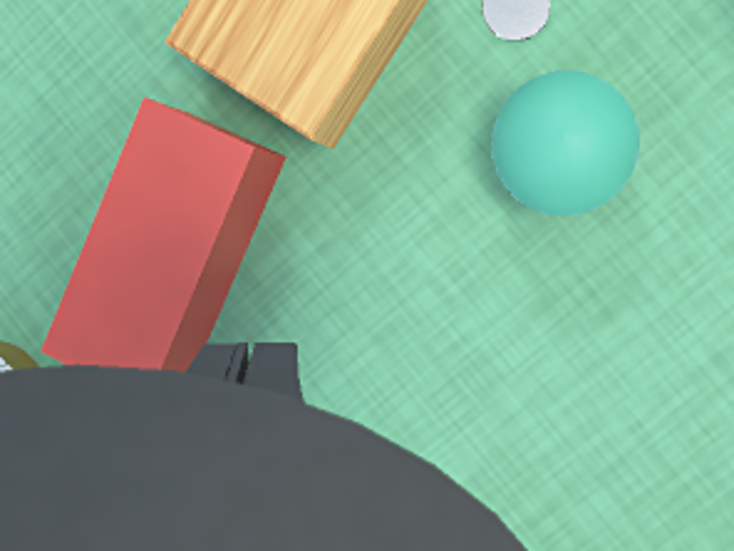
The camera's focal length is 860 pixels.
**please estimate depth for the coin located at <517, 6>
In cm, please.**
Approximately 27.1 centimetres.

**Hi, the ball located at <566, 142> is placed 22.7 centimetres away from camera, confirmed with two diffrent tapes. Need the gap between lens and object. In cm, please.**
The depth is 22.7 centimetres.

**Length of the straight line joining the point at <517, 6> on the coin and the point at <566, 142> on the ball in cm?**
Straight line: 6.3 centimetres.

